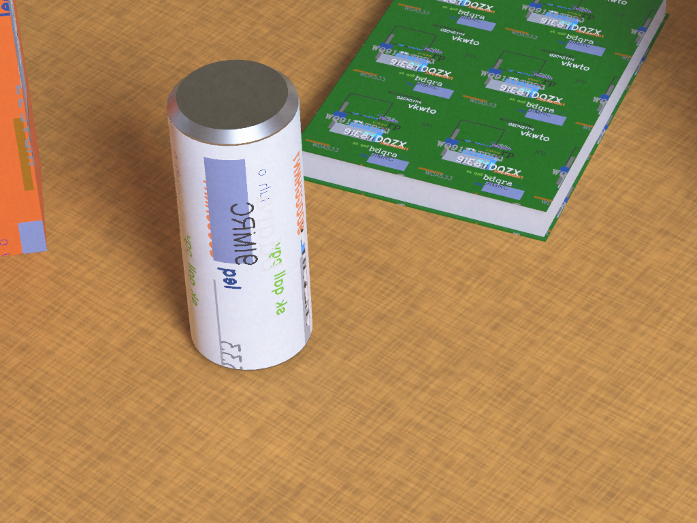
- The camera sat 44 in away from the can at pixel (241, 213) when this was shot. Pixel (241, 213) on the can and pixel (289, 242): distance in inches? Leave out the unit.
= 1.4
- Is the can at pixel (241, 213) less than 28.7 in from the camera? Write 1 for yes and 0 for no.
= 0
